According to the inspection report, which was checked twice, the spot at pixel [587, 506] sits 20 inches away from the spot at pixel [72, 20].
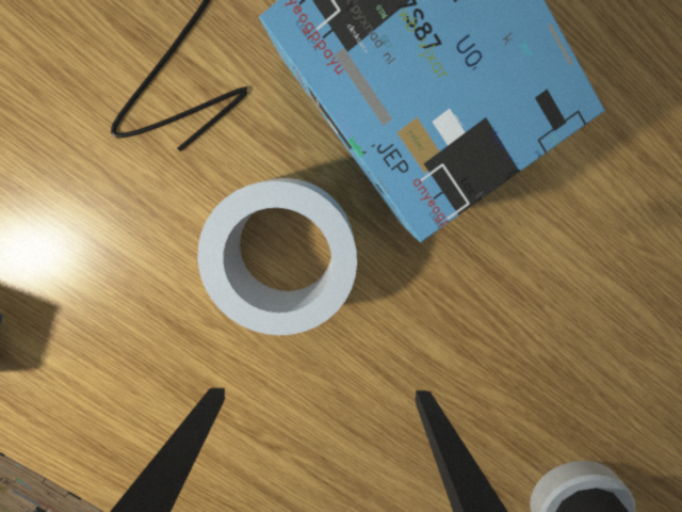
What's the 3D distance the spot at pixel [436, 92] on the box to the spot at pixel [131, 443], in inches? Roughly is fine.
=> around 14 inches
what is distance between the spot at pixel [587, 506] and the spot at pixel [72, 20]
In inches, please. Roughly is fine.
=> 20 inches
